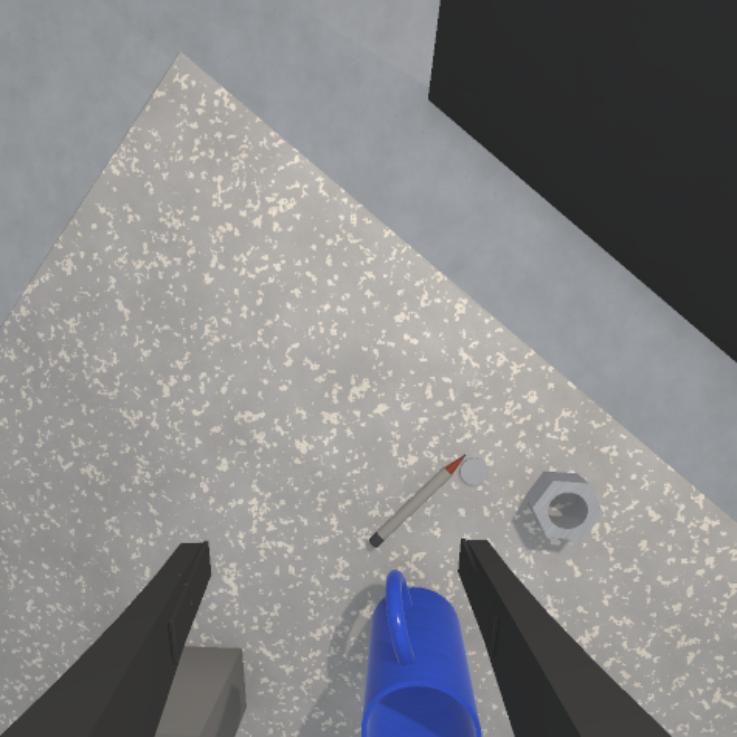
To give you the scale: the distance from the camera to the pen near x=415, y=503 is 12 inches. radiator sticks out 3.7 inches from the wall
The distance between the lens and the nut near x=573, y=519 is 11.7 inches.
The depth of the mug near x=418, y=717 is 11 inches.
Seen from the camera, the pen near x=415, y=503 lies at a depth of 12 inches.
